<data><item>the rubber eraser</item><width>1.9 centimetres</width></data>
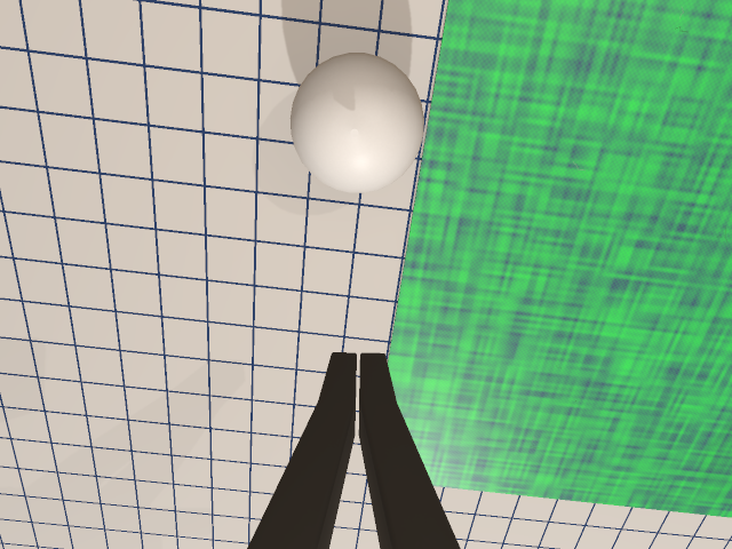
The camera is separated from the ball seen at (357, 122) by 17 centimetres.
